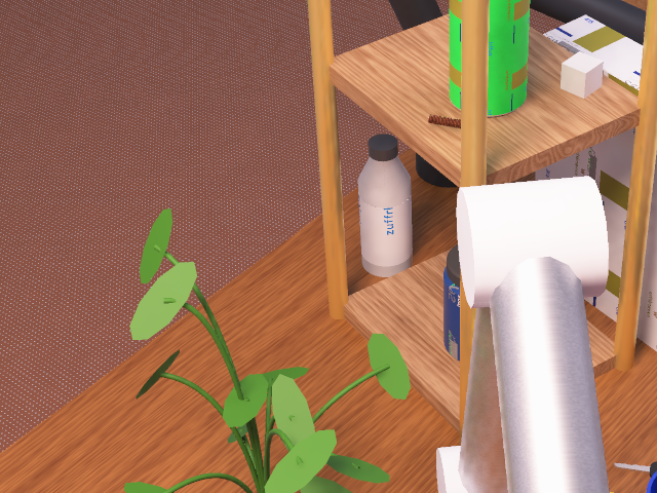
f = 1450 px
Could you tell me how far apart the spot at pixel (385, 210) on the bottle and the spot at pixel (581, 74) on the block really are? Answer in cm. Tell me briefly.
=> About 31.8 cm.
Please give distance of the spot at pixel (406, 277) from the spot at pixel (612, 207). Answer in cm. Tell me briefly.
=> They're about 23.6 cm apart.
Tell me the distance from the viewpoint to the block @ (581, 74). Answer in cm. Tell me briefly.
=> Close to 122.1 cm.
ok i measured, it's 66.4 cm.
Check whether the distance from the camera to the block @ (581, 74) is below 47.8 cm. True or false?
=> False.
